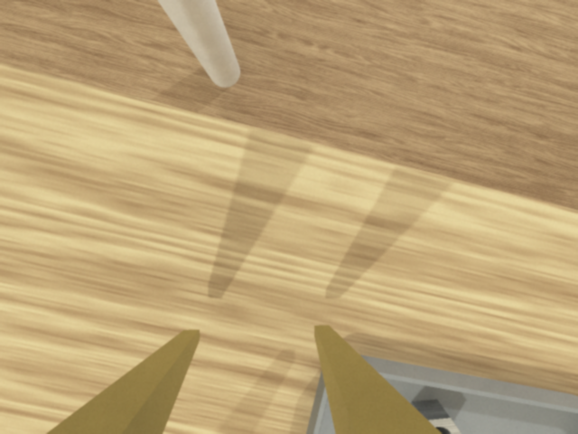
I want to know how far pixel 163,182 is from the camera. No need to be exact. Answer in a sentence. The camera is 15 centimetres from pixel 163,182.
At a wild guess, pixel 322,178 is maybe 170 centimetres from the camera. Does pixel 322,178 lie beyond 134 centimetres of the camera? nope
